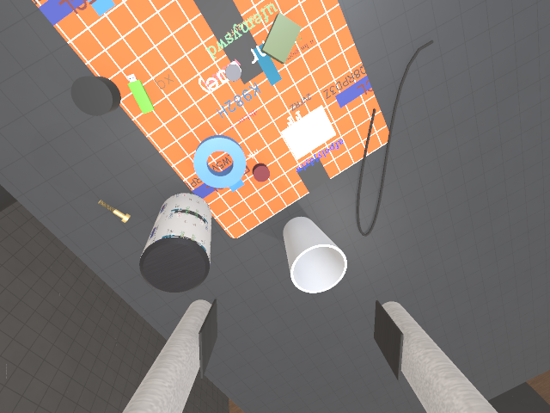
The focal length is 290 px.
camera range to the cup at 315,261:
40.3 centimeters
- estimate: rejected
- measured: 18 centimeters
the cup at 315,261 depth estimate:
18 centimeters
